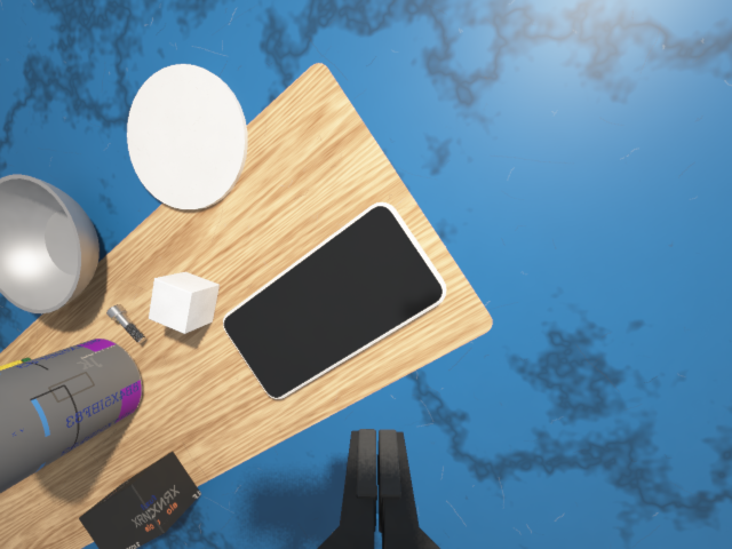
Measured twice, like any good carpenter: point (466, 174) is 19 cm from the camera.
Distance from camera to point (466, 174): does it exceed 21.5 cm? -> No.
